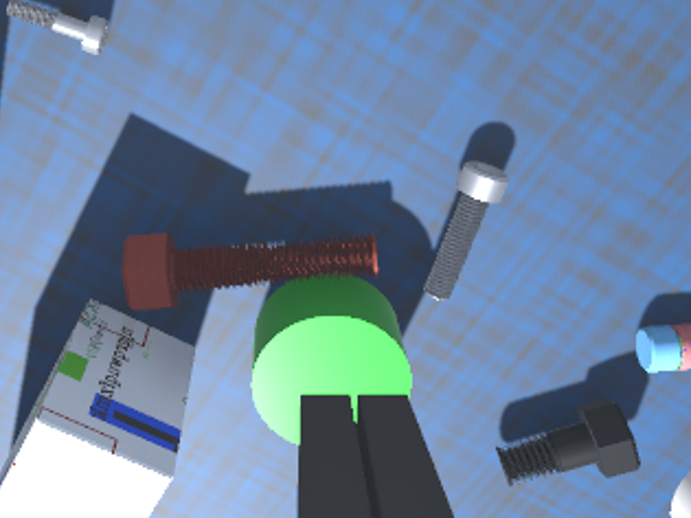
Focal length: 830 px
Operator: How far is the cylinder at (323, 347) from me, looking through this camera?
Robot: The cylinder at (323, 347) sits about 10.9 inches away.
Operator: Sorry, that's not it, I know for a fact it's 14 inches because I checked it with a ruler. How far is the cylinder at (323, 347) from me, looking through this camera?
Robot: It's 14 inches.
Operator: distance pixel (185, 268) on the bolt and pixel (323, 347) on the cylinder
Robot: 2.7 inches
